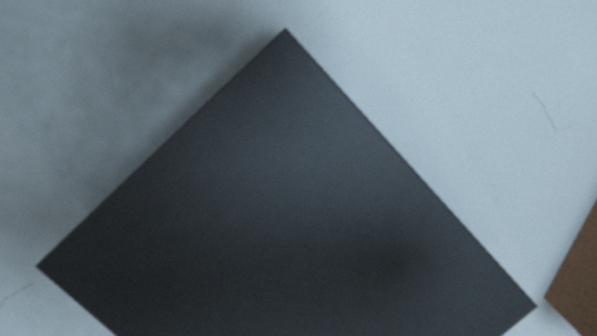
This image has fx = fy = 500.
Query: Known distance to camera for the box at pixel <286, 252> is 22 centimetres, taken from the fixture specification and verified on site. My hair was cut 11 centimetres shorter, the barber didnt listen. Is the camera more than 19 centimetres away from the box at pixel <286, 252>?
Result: yes
